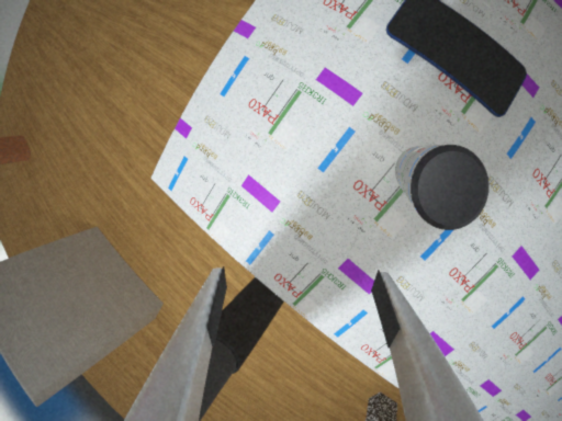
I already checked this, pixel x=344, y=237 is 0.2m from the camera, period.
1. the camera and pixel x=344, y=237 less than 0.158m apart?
No.
